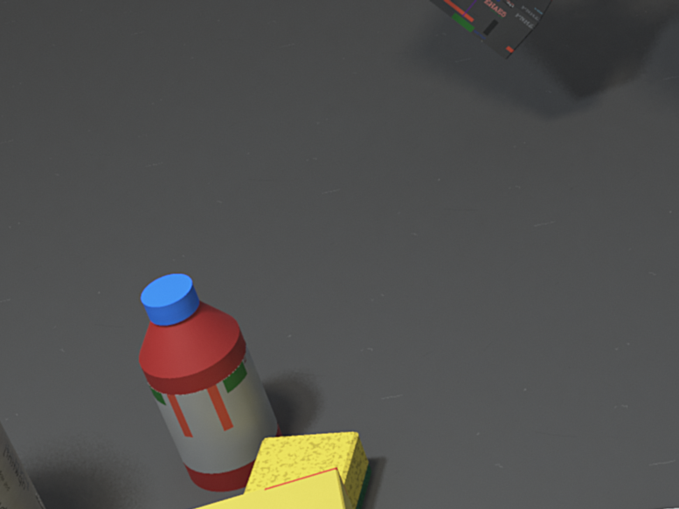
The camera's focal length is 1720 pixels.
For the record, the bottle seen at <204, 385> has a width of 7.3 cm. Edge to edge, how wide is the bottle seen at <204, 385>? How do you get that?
Physical size = 7.3 cm (from the question)
There's nothing to calculate: the width is 7.3 cm.
